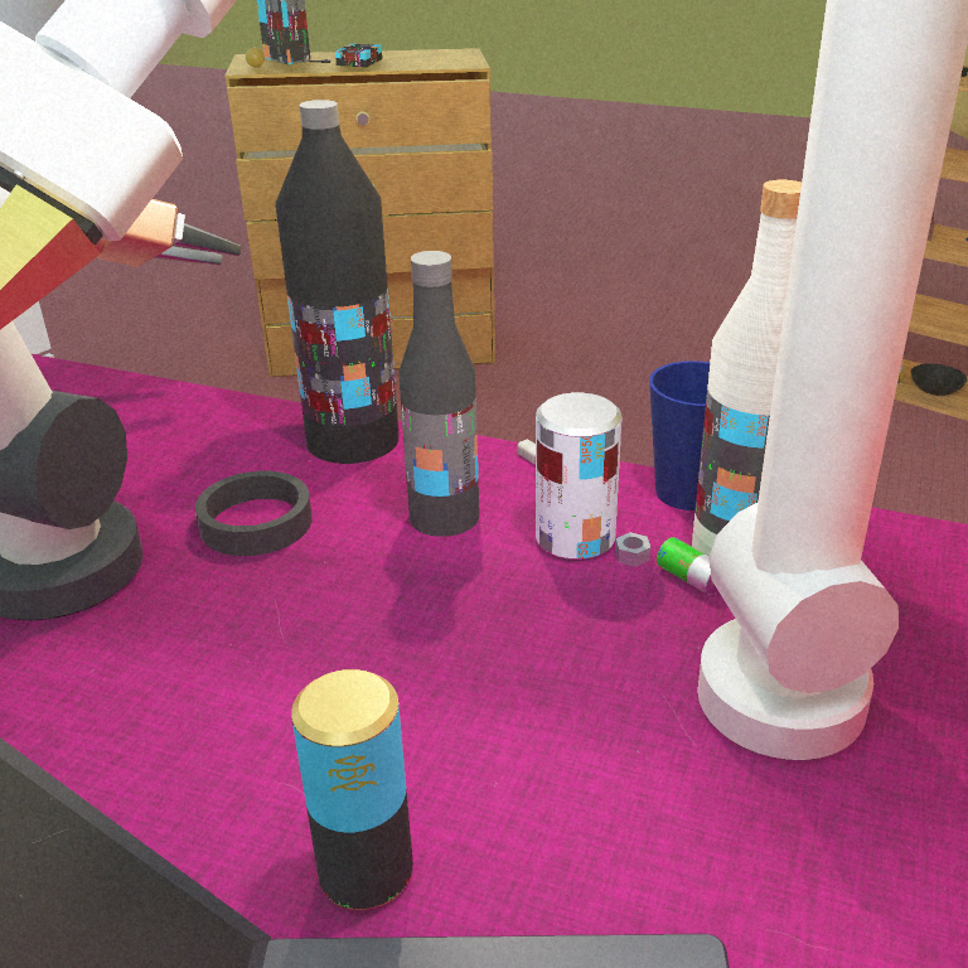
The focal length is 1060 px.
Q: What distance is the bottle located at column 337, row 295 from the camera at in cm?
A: 89 cm
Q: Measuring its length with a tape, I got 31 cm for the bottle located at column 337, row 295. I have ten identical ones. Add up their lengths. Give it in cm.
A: 310 cm
